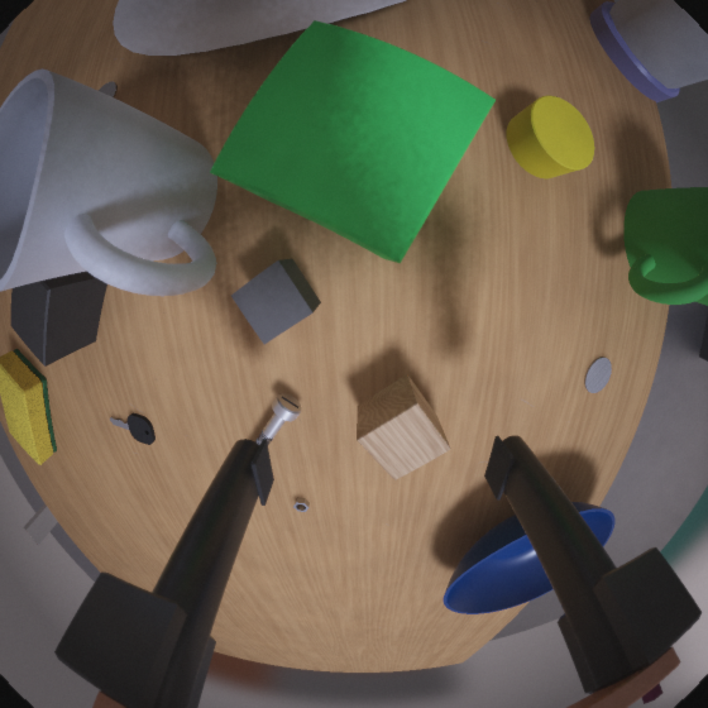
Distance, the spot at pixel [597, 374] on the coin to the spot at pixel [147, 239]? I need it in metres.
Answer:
It comes to 0.257 m.
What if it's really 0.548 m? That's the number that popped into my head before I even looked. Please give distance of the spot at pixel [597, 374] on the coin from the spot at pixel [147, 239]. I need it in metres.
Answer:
Approximately 0.257 m.
